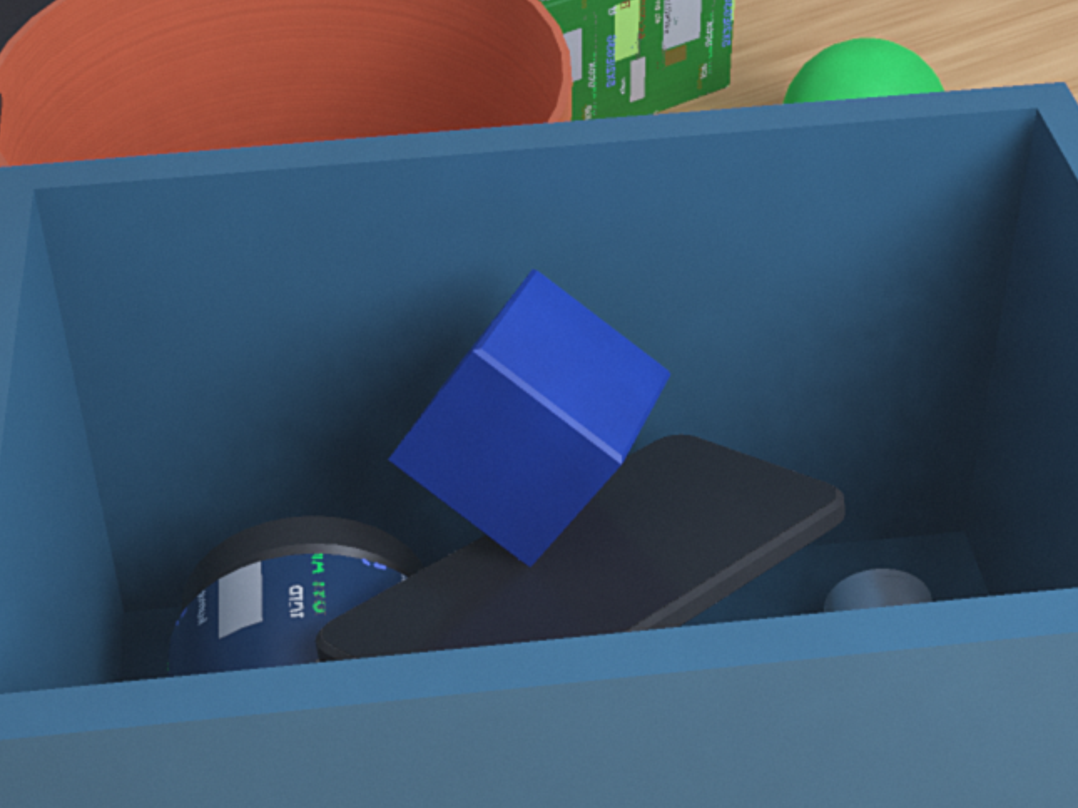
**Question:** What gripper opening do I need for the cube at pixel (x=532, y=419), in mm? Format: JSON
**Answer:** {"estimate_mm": 48}

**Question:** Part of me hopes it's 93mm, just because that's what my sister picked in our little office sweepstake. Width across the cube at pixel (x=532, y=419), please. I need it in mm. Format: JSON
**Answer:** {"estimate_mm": 48}

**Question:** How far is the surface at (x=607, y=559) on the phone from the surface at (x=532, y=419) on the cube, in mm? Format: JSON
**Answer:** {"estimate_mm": 49}

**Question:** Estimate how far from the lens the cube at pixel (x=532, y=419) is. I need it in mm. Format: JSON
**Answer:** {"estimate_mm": 514}

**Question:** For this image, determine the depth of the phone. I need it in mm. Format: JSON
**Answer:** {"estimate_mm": 537}

